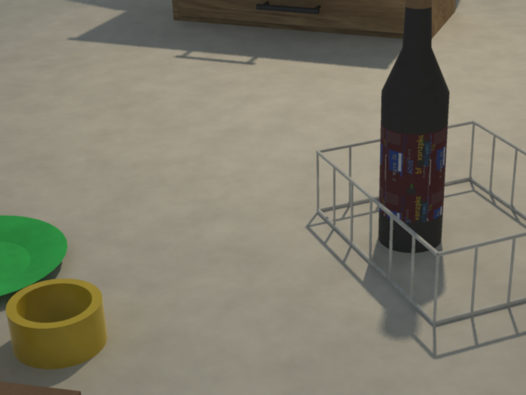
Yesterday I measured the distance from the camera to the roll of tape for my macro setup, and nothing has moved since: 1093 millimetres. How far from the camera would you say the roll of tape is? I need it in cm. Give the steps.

Depth ≈ 109.3 cm (as stated)
Answer: 109.3 cm
